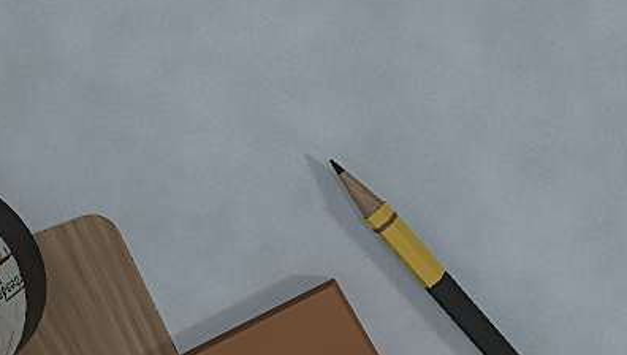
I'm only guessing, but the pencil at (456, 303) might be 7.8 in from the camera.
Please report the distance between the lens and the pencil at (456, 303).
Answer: 9.6 in.
